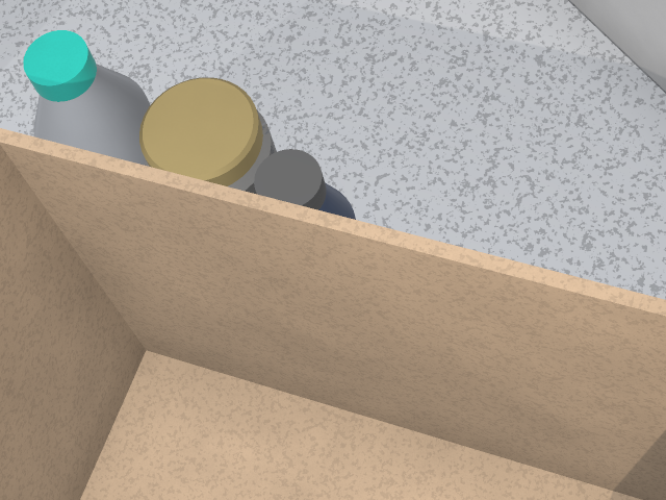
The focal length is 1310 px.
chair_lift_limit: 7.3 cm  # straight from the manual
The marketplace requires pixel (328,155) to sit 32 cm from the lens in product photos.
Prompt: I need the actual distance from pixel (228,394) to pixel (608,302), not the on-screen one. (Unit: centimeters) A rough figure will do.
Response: Approx. 29 cm.

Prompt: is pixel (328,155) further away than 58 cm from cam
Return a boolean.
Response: True

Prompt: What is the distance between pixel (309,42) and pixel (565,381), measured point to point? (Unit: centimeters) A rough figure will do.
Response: Approx. 33 cm.

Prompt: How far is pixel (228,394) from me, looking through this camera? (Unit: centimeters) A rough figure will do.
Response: Approx. 69 cm.

